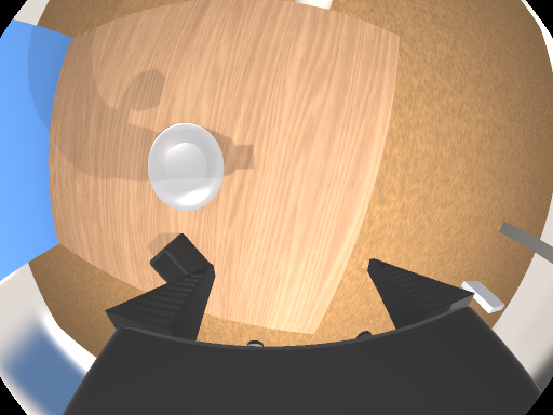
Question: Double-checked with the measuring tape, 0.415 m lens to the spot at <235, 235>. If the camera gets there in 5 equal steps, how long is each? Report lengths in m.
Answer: 0.083

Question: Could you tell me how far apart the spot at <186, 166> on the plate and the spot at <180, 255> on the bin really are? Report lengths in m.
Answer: 0.179

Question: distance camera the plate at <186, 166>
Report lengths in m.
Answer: 0.375

